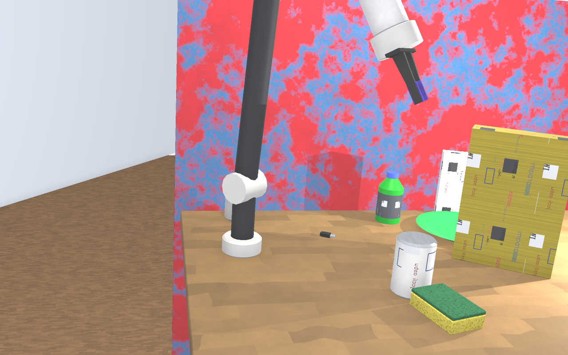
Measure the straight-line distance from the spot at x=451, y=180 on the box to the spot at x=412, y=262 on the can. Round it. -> 54 cm
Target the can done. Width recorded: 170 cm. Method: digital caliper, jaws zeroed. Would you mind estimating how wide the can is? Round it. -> Roughly 7 cm. The 170 cm figure must have the wrong number or unit.
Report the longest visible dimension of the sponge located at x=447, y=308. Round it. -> 12 cm
